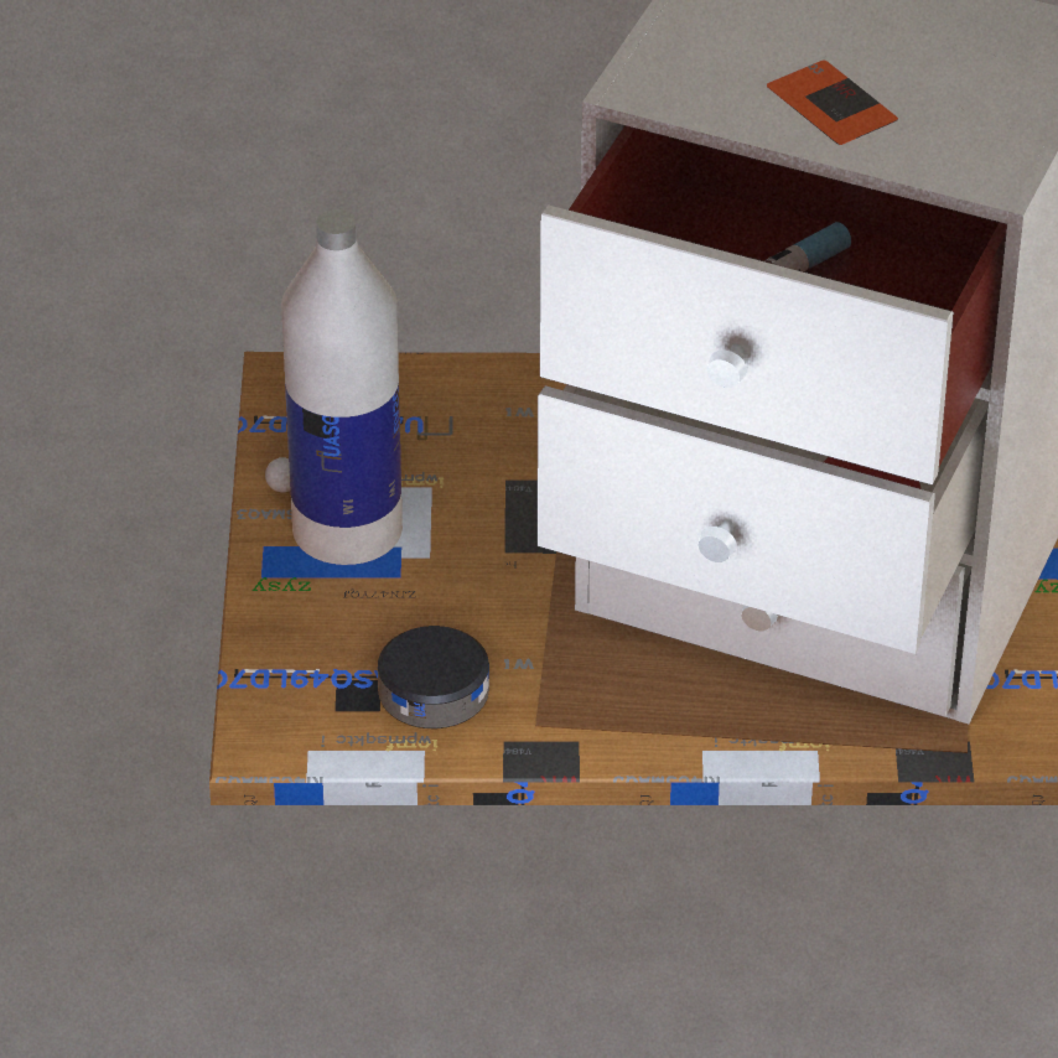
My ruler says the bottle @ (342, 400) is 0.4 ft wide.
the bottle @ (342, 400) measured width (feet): 0.4
